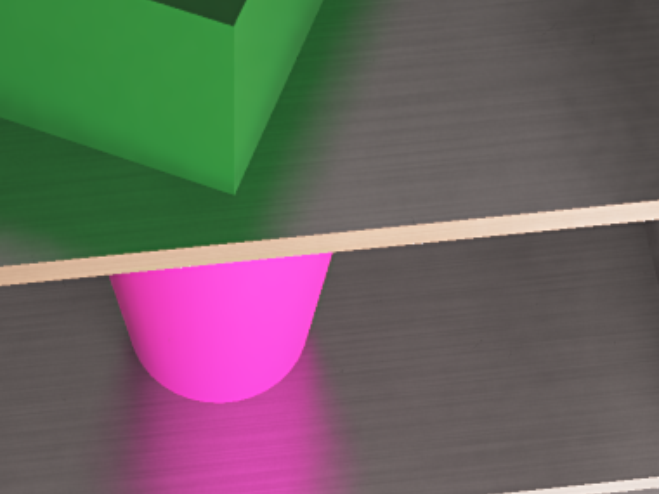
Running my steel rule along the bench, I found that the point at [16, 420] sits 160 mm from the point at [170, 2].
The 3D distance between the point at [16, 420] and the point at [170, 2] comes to 160 mm.
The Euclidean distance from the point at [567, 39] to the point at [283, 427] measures 121 mm.
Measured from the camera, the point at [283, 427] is 401 mm away.
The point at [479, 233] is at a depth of 301 mm.
